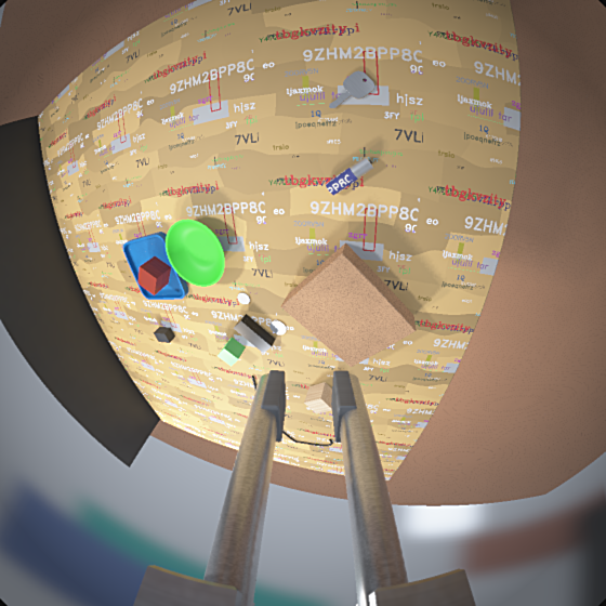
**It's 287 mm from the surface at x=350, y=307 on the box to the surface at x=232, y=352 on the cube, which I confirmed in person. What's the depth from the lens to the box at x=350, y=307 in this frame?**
That's 394 mm.

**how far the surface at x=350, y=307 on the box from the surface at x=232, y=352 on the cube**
It comes to 287 mm.

